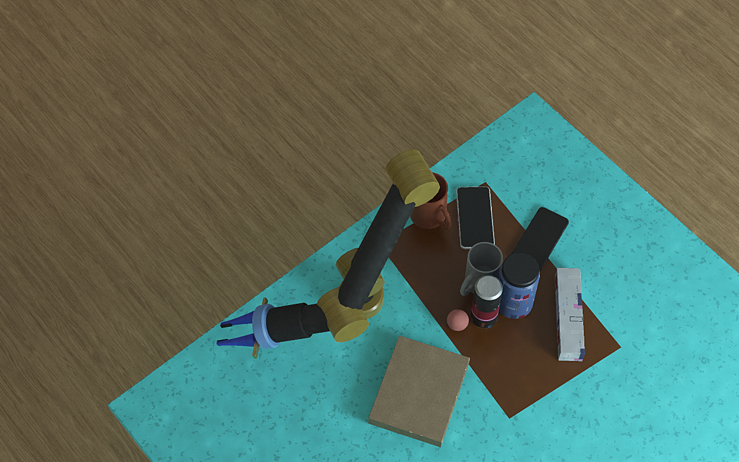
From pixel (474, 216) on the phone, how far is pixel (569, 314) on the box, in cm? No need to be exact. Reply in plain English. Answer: Looks like 30 centimeters.
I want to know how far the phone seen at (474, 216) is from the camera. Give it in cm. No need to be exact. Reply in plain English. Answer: Depth: 257 centimeters.
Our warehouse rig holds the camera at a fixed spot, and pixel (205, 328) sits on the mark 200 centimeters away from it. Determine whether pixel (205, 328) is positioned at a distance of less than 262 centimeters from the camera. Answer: Yes.
